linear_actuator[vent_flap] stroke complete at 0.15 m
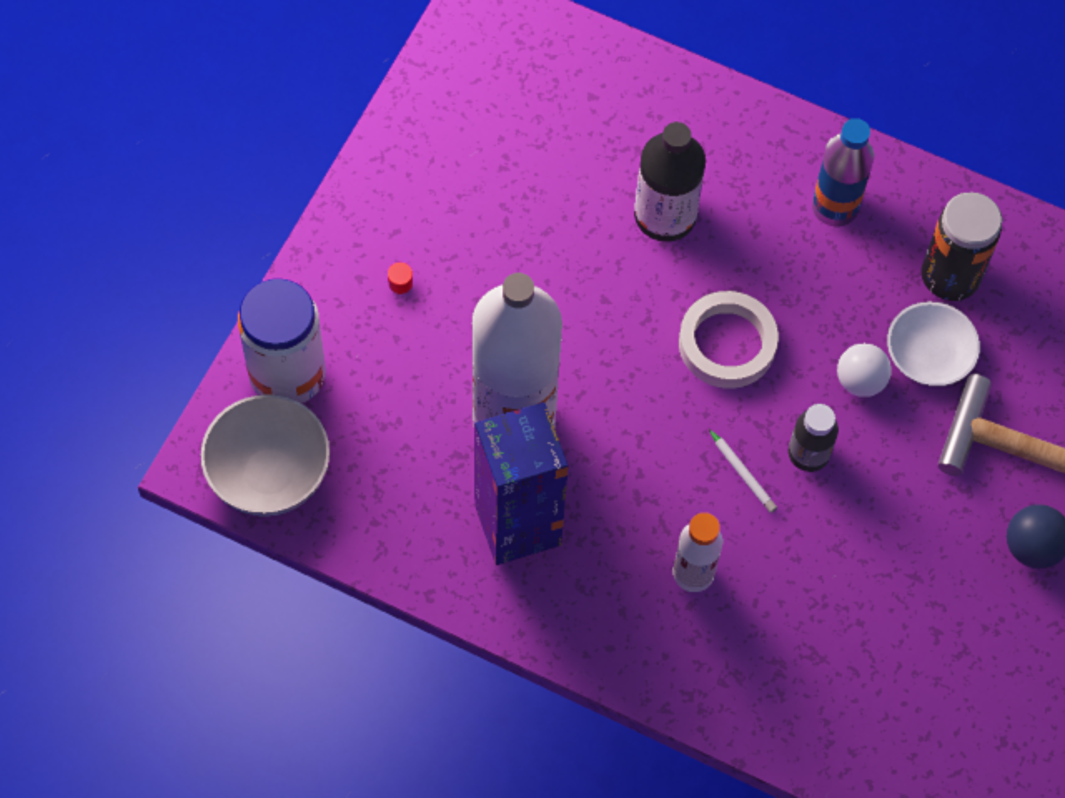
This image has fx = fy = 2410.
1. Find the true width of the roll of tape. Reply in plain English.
0.1 m, roughly.
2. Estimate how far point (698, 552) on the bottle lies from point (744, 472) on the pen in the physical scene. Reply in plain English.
roughly 0.17 m
